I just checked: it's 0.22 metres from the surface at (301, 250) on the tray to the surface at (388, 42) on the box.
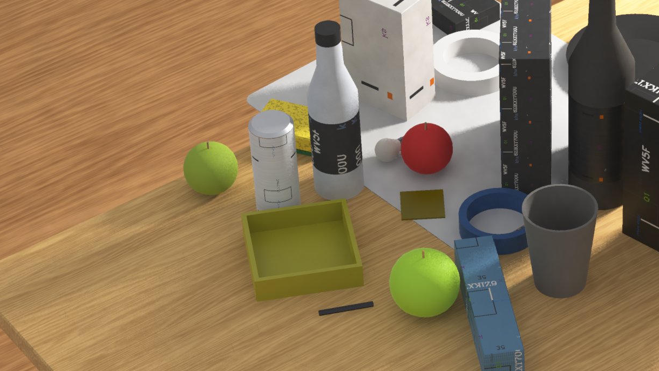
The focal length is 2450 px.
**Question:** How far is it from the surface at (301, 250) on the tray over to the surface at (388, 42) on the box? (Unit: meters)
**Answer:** 0.22 metres

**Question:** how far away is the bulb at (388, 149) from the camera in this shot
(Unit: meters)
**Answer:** 2.18 metres

